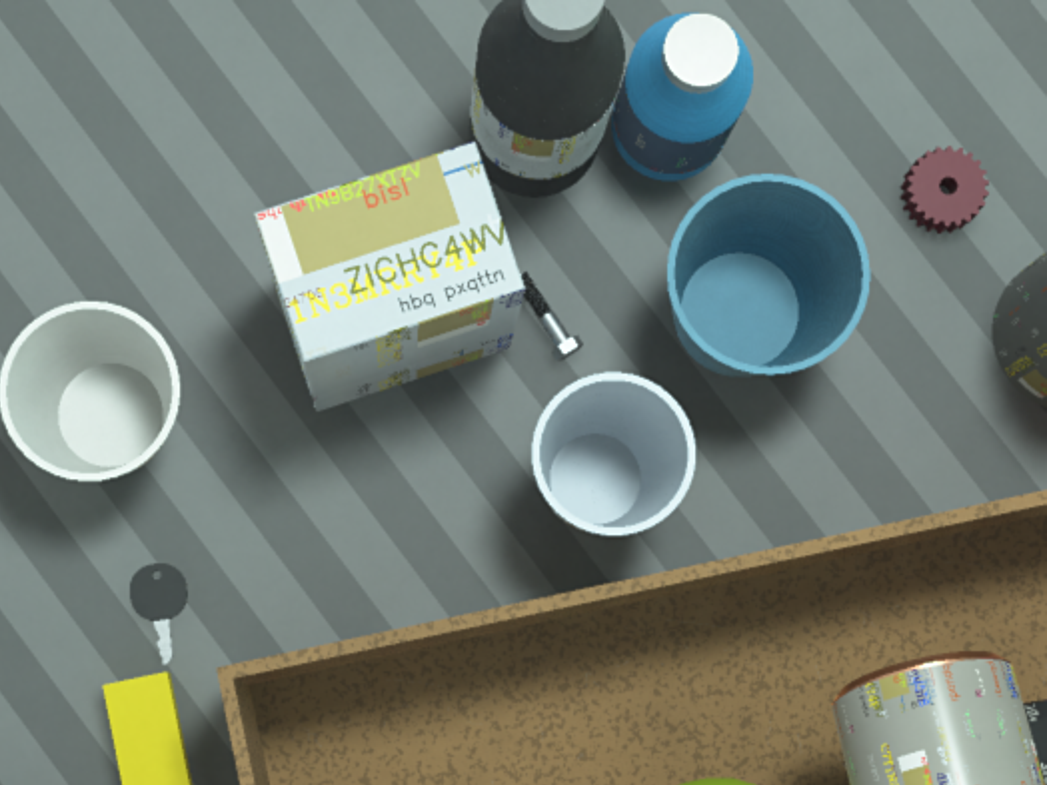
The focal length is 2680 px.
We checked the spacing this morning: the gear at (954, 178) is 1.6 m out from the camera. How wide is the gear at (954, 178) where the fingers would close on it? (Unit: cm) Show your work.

Depth = 160.0 cm (your figure)
Endpoints: (915, 218), (971, 161)
Apparent span = sqrt((971 - 915)^2 + (218 - 161)^2) = 80 px
Actual span = depth * apparent span / focal length = 160.0 * 80 / 2680 = 4.8 cm
